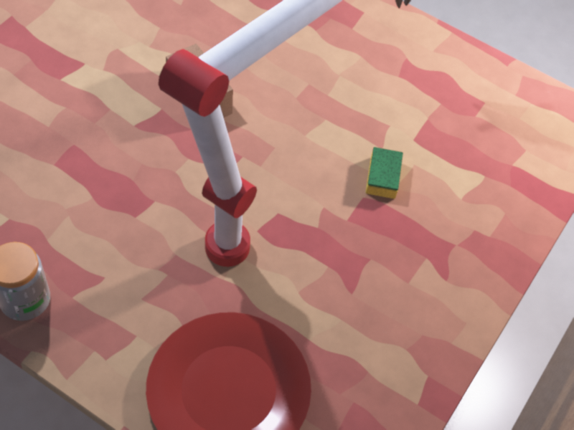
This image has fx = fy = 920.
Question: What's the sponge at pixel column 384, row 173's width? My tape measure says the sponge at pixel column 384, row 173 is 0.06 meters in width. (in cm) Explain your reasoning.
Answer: Physical size = 6.0 cm (as stated)
Answer: 6.0 cm
